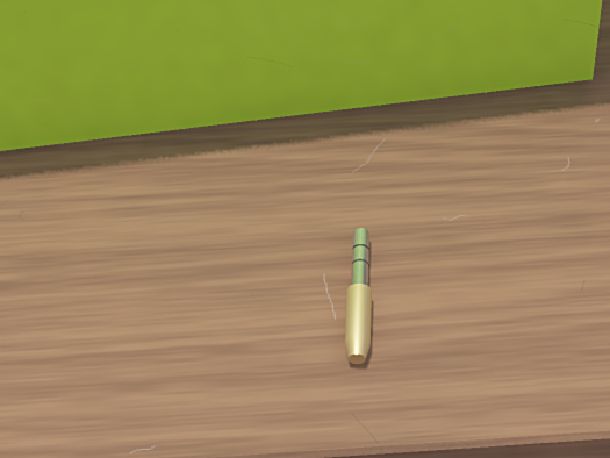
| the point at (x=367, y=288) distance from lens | 831 mm |
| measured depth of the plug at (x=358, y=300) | 825 mm |
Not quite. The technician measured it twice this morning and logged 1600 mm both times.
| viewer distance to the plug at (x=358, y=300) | 1600 mm |
